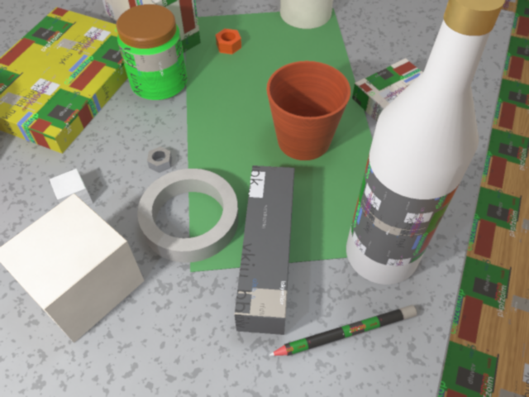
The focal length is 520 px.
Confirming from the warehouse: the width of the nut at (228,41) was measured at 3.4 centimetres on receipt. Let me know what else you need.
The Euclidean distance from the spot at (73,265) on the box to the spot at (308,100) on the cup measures 33 centimetres.
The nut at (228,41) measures 3.4 centimetres across.
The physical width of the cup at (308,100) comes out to 8.4 centimetres.
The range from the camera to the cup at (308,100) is 61.8 centimetres.
